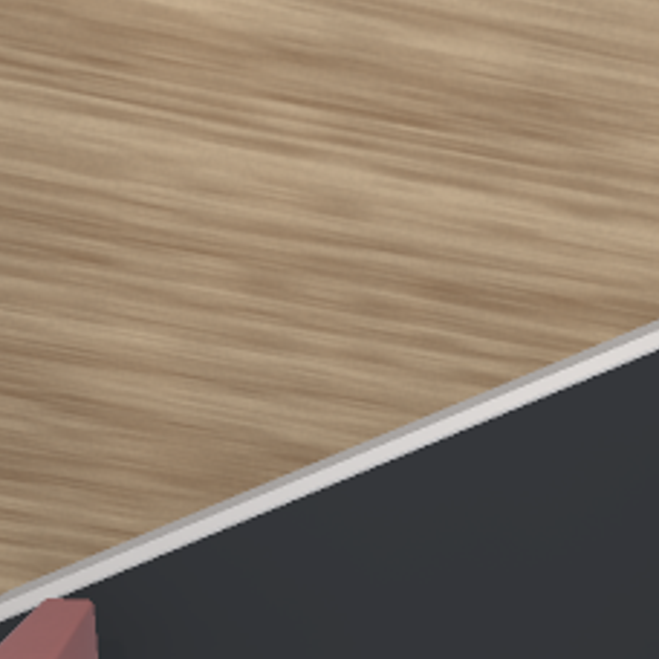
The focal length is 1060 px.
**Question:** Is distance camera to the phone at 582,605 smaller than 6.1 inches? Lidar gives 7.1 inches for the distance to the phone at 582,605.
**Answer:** No.

